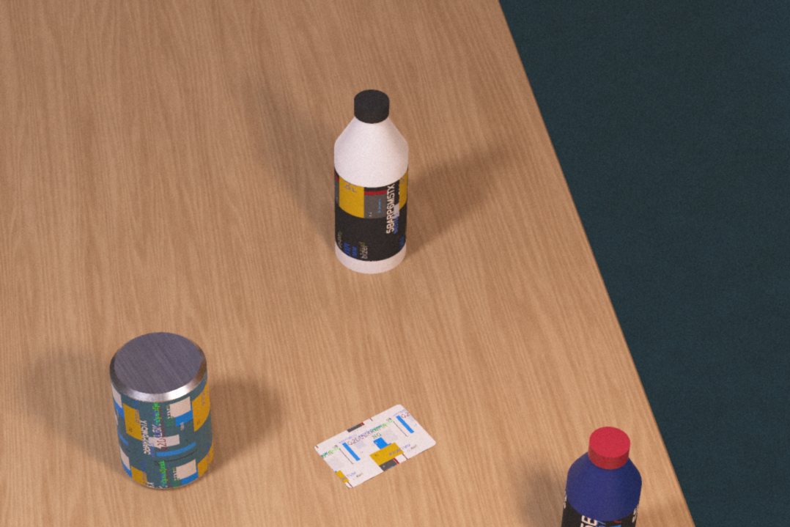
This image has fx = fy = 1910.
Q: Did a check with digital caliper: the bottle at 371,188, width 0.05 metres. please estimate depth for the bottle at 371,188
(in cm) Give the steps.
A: Real size = 5.0 cm (as stated)
Edge pixels: (334, 181), (407, 181)
Size in pixels = 407 − 334 = 73 px
Distance from the camera = focal length × real size ÷ size in pixels = 1910 × 5.0 ÷ 73 = 130.8 cm
